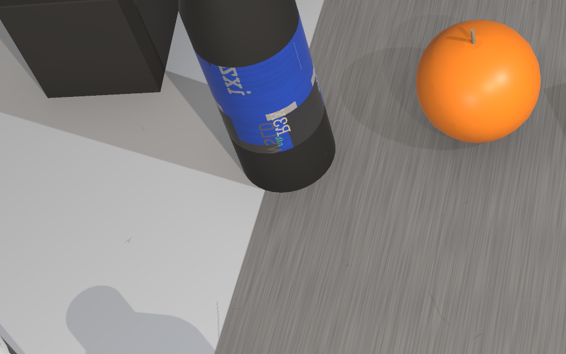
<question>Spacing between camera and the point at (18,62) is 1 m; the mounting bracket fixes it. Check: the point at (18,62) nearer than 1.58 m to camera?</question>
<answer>Yes</answer>
